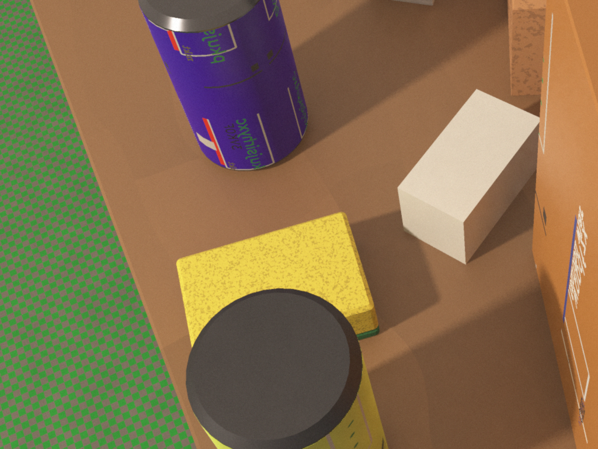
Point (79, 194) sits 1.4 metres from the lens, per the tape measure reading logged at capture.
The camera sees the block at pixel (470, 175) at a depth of 0.401 metres.
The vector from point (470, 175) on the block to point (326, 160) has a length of 0.082 metres.
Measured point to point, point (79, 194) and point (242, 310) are 1.131 metres apart.
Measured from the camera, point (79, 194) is 1.4 metres away.
